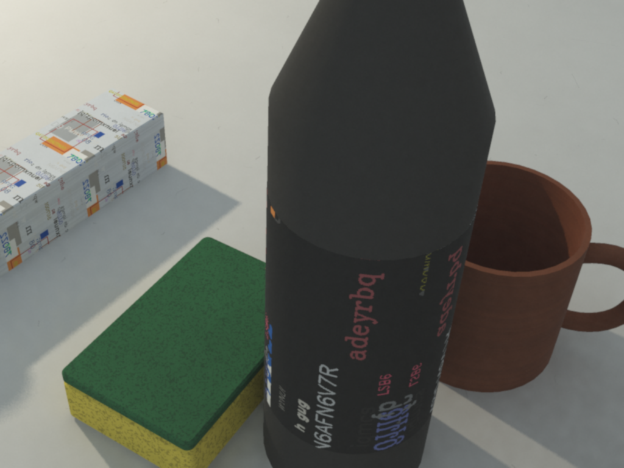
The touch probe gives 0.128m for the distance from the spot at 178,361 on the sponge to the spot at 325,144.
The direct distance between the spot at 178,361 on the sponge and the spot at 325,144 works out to 0.128m.
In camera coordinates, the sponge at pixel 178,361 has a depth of 0.303m.
